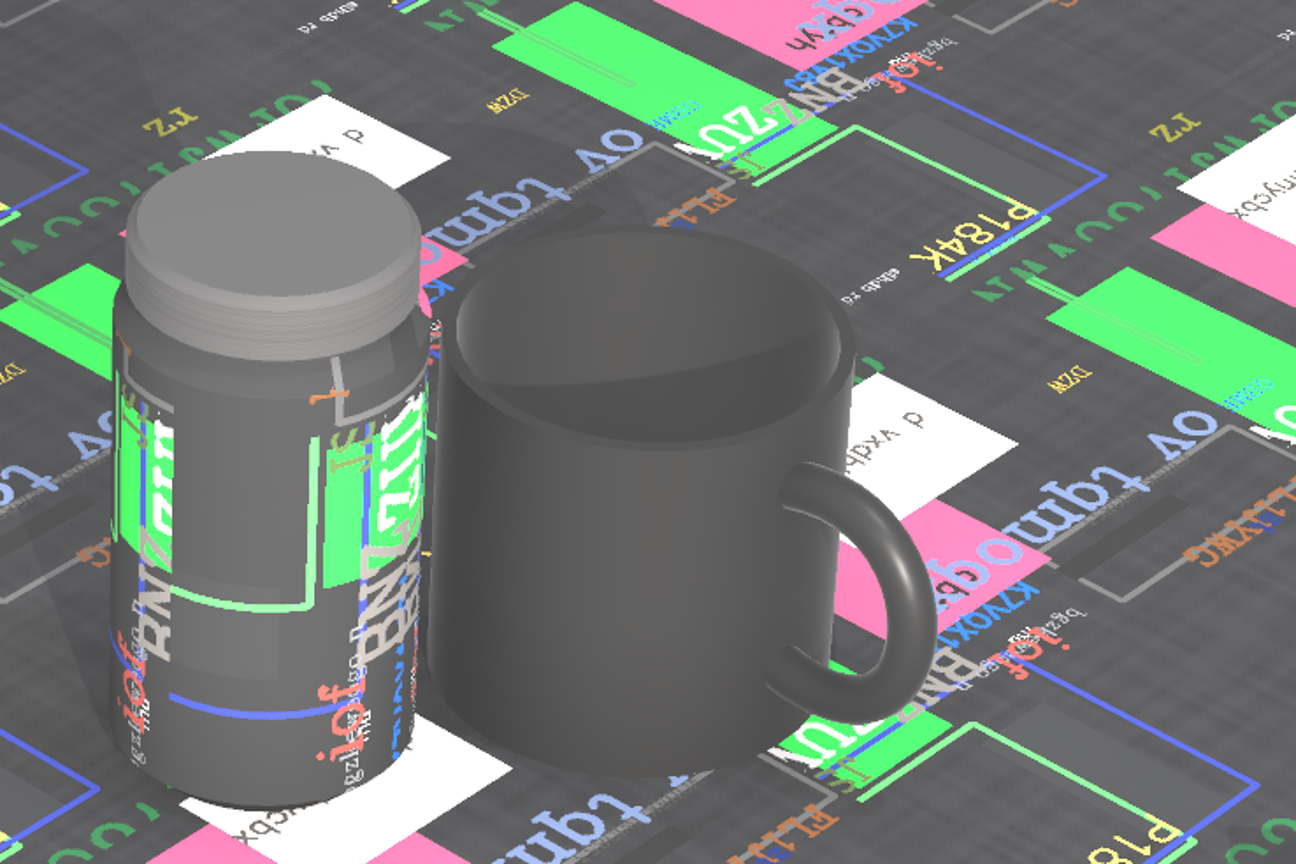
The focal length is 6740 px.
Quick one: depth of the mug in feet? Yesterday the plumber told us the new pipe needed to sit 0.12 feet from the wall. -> 4.3 feet.
